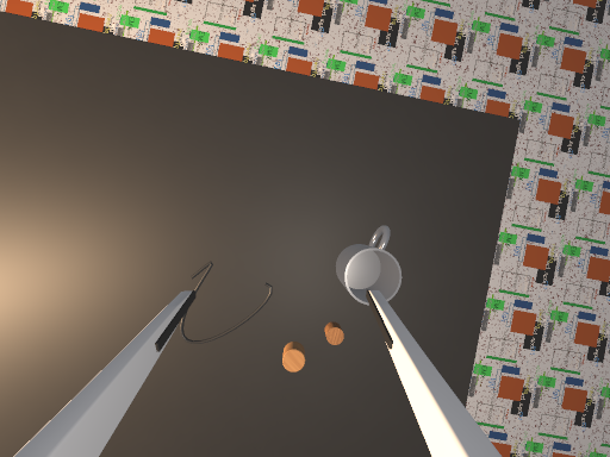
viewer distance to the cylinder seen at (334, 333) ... 392 mm
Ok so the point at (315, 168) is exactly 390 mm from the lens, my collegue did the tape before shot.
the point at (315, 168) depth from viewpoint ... 390 mm
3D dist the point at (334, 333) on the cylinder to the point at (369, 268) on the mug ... 112 mm
